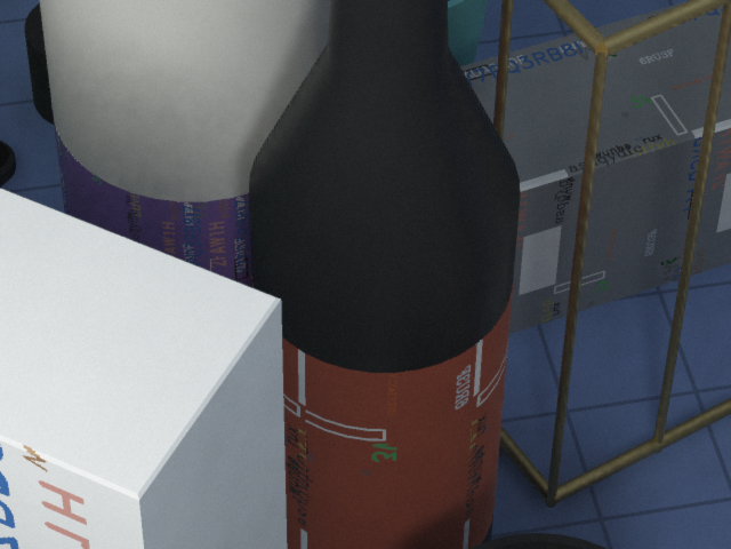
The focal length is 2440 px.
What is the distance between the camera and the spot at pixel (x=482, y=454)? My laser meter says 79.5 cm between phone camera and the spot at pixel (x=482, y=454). 79.5 cm
